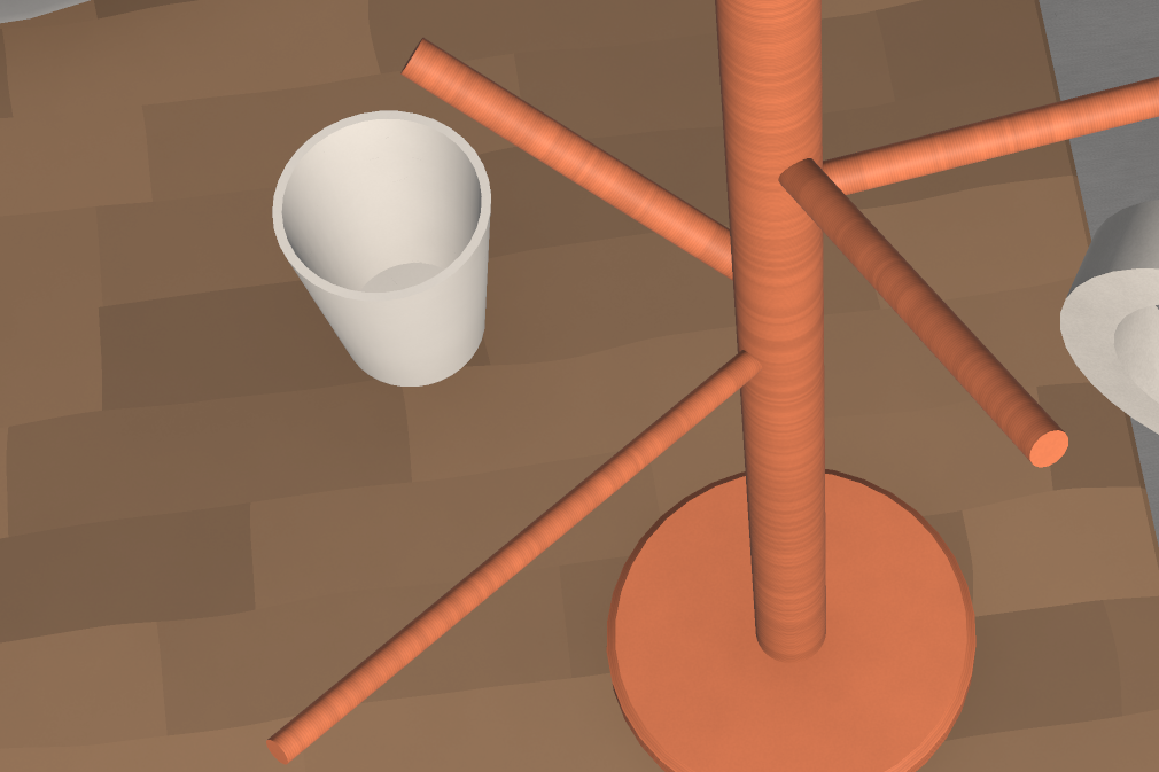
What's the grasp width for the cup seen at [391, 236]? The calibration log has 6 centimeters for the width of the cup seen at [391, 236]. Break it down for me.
Physical span: about 6.0 cm, as given
So the width is 6.0 cm.
